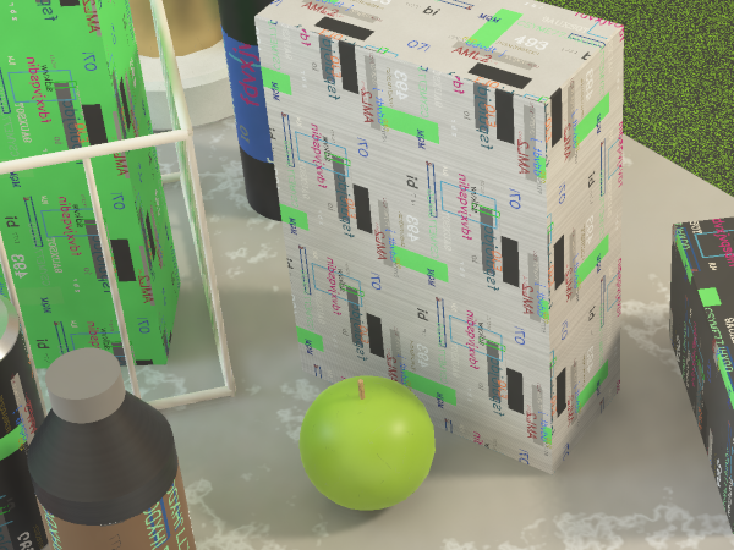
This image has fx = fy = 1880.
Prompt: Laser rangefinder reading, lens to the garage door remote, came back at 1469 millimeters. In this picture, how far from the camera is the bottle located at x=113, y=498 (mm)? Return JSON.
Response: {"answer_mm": 750}

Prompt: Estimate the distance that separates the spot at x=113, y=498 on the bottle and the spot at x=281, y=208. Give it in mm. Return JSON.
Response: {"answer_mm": 182}

